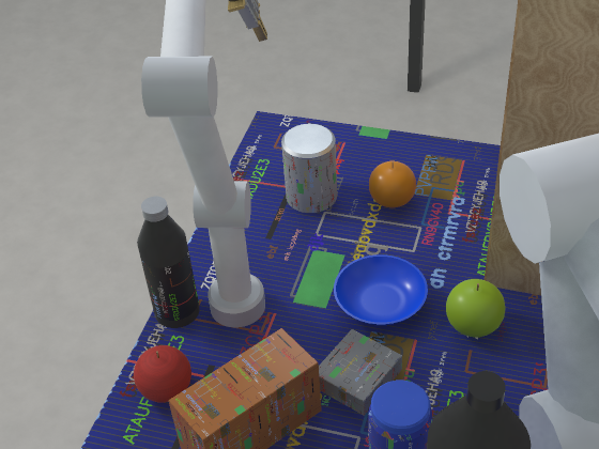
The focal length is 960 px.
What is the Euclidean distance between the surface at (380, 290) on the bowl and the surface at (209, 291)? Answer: Close to 22.3 centimeters.
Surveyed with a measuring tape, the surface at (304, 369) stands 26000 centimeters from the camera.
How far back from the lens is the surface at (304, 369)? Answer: It looks closer to 105.8 centimeters, so I'd double-check that 26000 centimeters.
